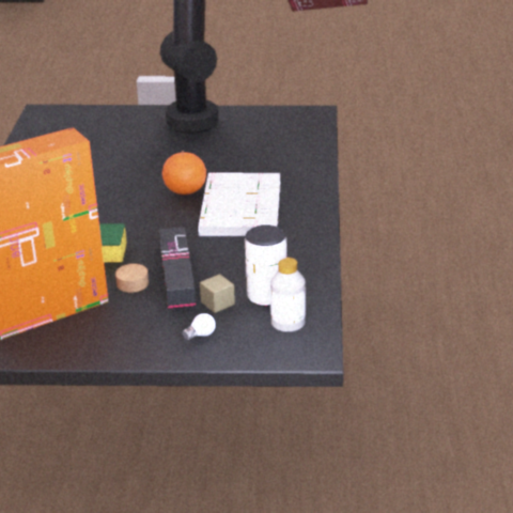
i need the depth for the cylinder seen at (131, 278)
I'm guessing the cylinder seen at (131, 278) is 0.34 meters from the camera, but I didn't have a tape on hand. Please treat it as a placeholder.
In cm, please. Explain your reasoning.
Physical span ≈ 5.1 cm
Opposite edges: (117, 277), (148, 277)
Span in pixels = 148 - 117 = 31 px
Focal length ≈ 1100 px
Distance from the camera = focal length · physical span / span in pixels = 1100 · 5.1 / 31 = 181.0 cm
